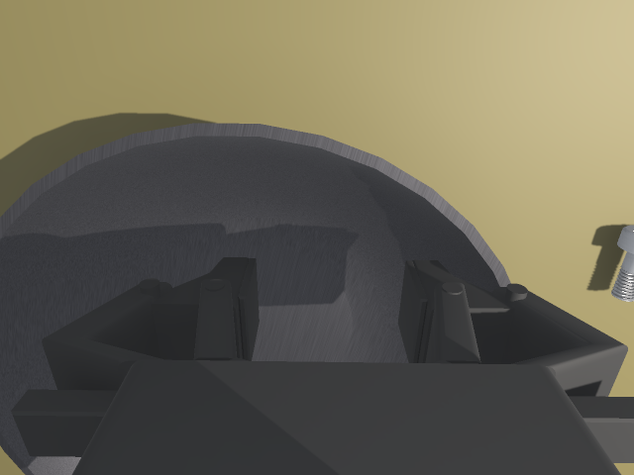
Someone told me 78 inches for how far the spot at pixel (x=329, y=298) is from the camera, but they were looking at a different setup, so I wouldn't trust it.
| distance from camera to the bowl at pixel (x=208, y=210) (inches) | 5.9 |
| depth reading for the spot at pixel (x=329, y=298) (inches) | 6.6 |
